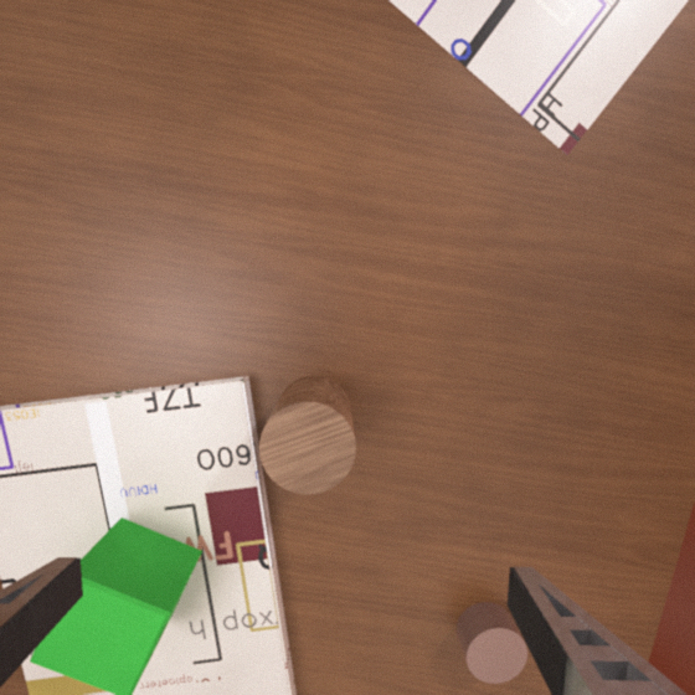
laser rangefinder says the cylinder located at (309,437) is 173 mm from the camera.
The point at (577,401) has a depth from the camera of 234 mm.
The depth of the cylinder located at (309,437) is 173 mm.
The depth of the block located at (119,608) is 177 mm.
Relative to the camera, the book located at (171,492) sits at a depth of 219 mm.
